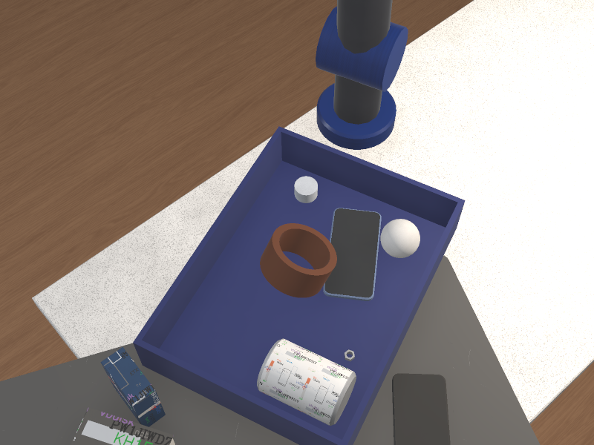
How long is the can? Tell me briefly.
around 0.115 m
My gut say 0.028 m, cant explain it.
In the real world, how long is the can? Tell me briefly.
My estimate is 0.115 m.
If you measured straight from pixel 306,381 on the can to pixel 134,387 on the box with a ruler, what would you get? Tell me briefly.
I get 0.211 m.
